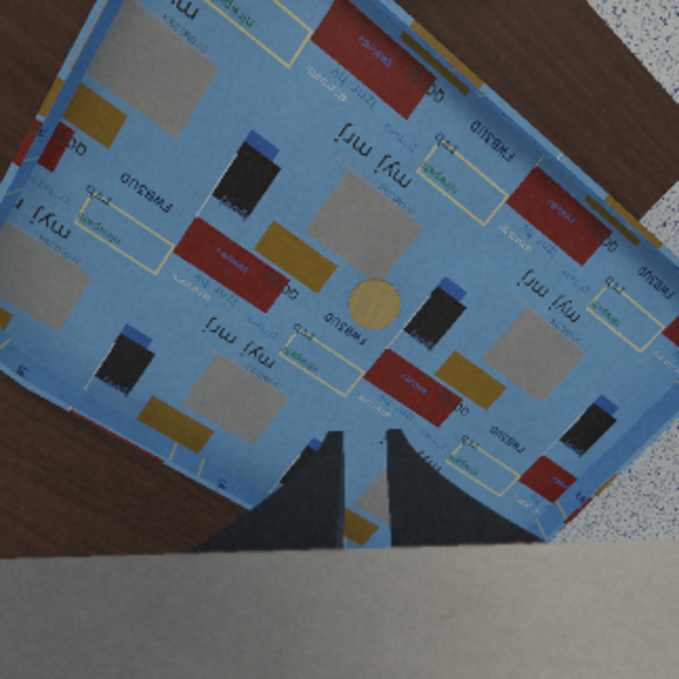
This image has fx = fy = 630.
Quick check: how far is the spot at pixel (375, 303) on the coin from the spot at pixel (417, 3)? Approximately 10.2 cm
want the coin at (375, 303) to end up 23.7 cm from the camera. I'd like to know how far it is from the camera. Approximately 24.2 cm
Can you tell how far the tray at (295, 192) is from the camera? Approximately 22.9 cm
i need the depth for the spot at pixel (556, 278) Approximately 24.2 cm
